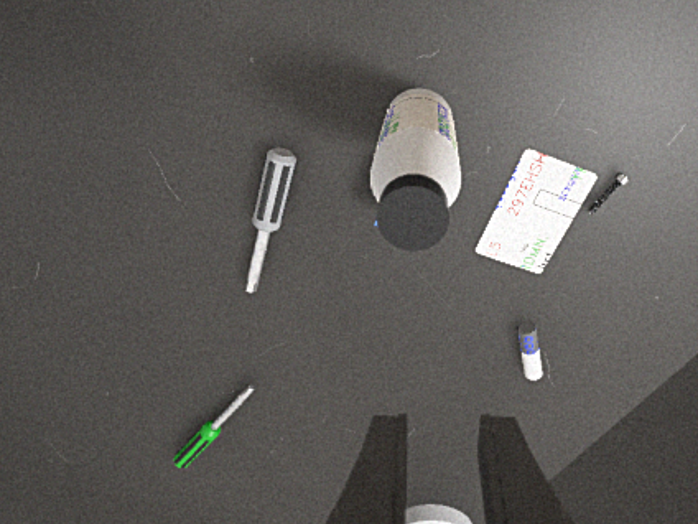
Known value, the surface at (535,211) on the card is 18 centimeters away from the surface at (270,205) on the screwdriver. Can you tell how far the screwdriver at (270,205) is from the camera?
around 33.9 centimeters
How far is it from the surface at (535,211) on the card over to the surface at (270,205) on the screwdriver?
18 centimeters
